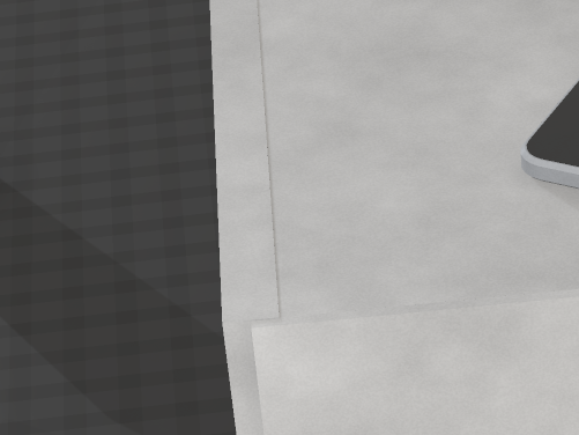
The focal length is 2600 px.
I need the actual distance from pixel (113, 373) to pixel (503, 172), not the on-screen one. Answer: 459 millimeters
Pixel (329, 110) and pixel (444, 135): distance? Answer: 43 millimeters
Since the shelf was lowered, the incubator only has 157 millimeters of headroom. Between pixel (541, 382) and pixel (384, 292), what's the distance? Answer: 56 millimeters
